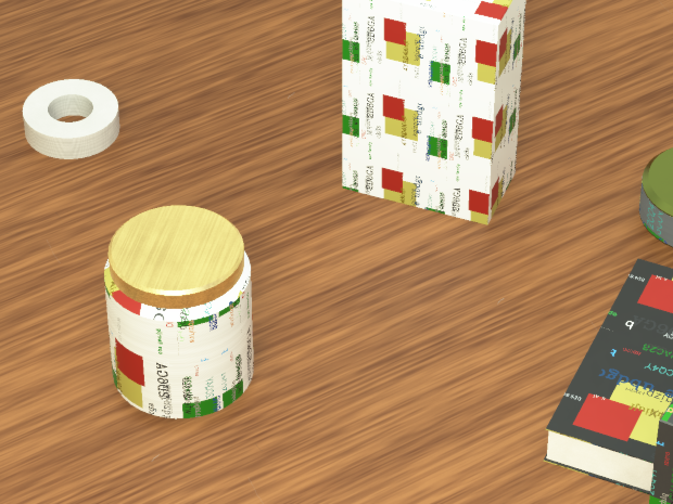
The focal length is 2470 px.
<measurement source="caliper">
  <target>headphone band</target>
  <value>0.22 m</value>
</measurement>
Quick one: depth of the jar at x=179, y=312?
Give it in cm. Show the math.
Actual span ~ 8.7 cm
Edges: (108, 314), (251, 308)
Span in pixels = sqrt((251 - 108)**2 + (314 - 308)**2) = 143 px
Distance from the camera = focal length * actual span / span in pixels = 2470 * 8.7 / 143 = 150.3 cm
